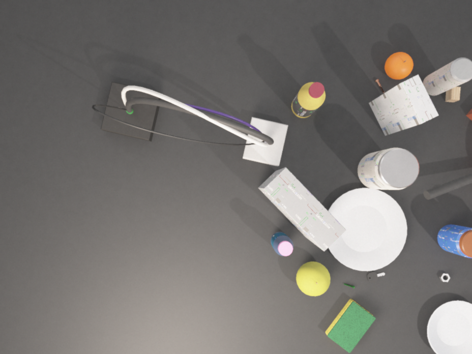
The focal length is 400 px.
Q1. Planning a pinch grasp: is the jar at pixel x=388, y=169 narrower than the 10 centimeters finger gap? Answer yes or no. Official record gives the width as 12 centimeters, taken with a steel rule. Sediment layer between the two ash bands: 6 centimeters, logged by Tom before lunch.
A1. no

